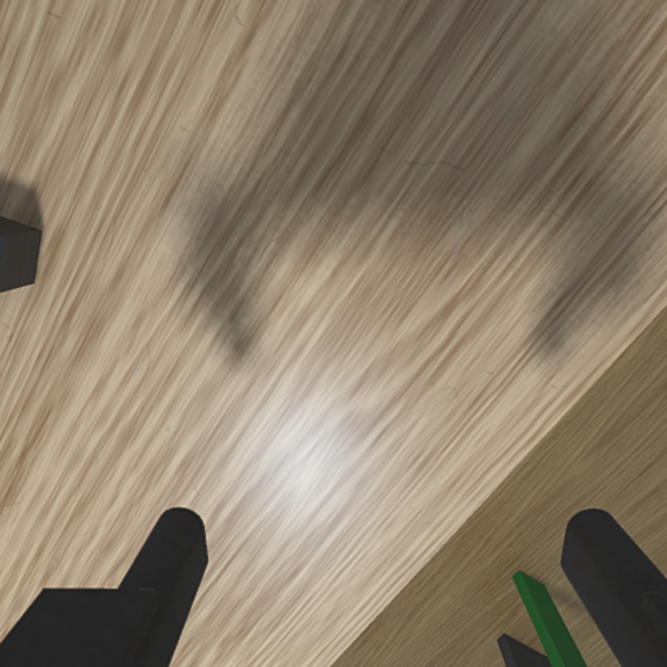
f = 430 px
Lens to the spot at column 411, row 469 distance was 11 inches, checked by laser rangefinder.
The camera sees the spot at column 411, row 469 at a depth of 11 inches.
